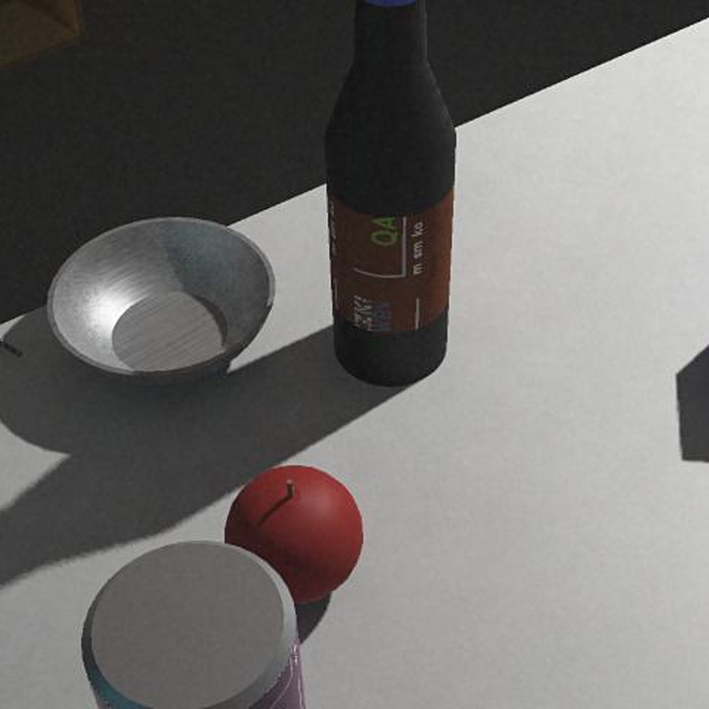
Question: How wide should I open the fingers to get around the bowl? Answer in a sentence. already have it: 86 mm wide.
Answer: In reality, the bowl is 86 mm wide.

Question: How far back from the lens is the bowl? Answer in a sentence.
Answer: The depth of the bowl is 527 mm.

